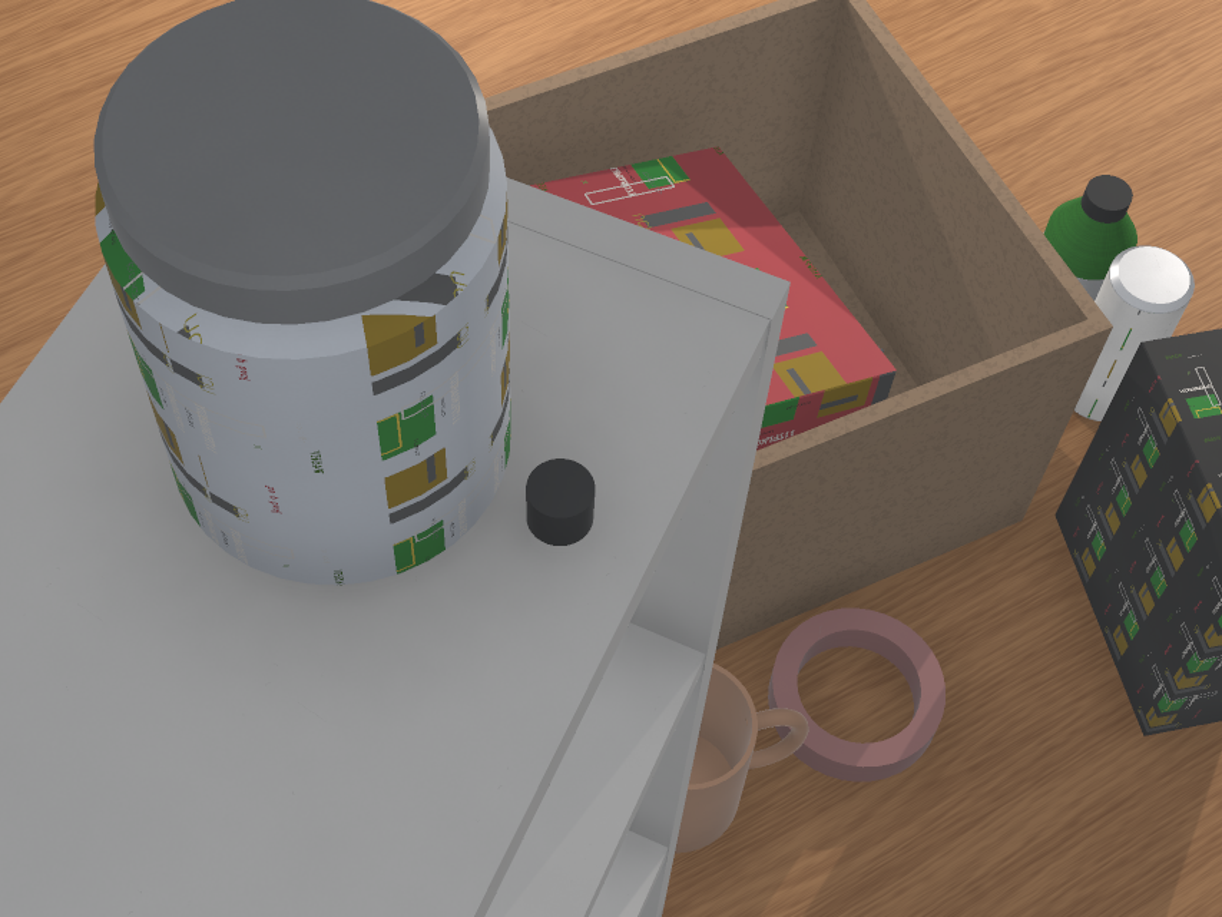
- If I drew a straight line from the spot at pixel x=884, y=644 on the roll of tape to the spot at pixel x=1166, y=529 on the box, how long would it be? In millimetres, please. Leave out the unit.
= 189
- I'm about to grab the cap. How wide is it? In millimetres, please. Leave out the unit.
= 17
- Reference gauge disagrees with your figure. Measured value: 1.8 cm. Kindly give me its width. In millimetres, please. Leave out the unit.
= 18
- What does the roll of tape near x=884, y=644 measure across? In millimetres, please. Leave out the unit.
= 114
